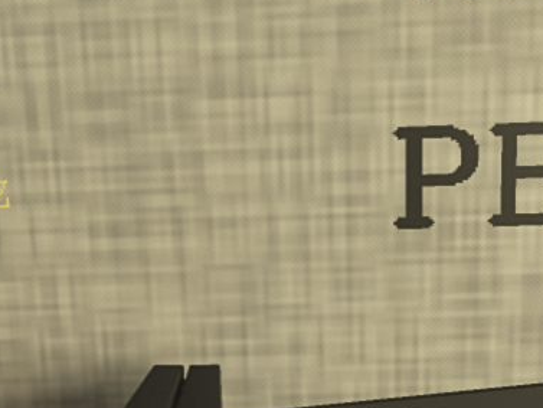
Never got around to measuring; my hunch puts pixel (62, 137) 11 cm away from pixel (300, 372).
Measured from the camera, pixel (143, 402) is 9 cm away.
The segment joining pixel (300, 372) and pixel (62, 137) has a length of 8.3 cm.
